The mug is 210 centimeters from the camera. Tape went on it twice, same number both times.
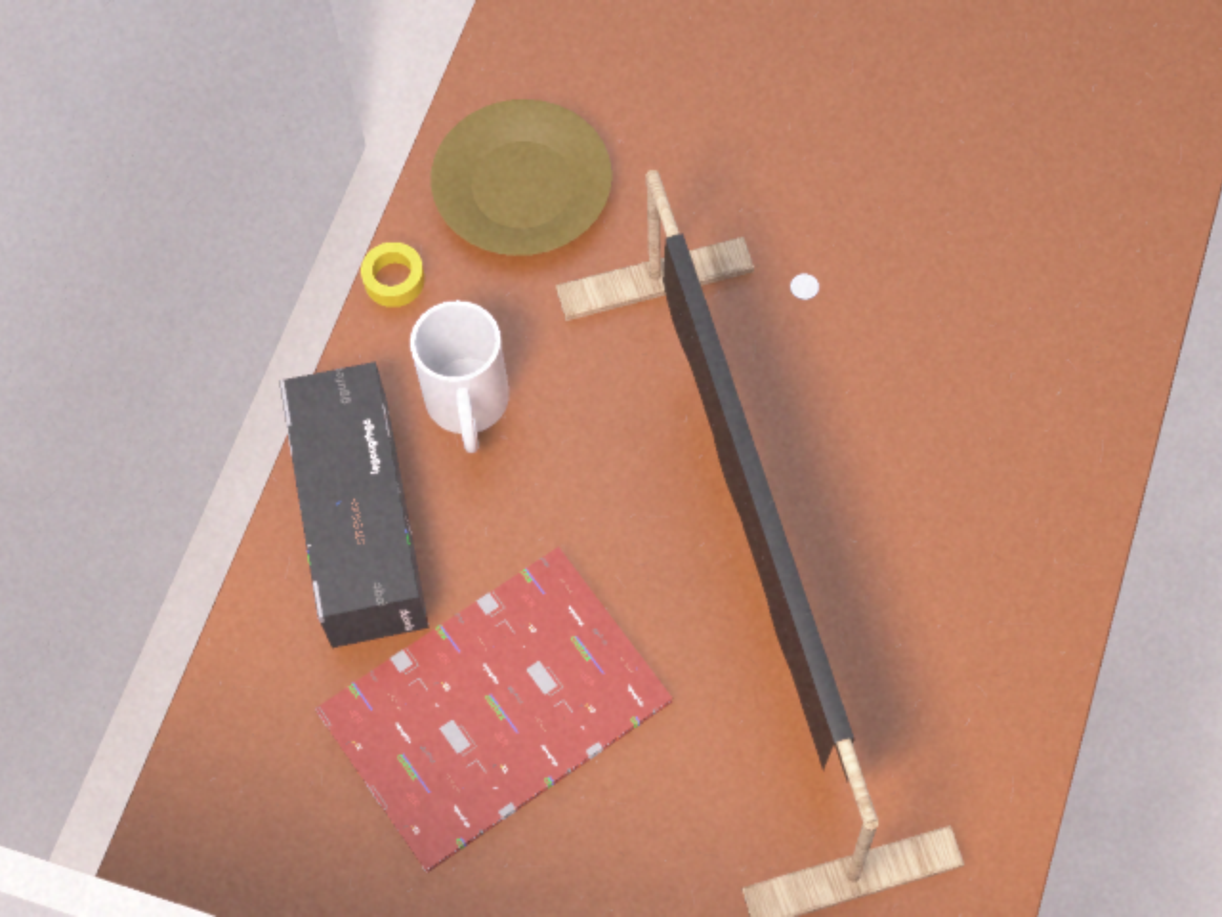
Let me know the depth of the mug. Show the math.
Depth = 210.0 cm (your figure)
There's nothing to calculate: the depth is 210.0 cm.
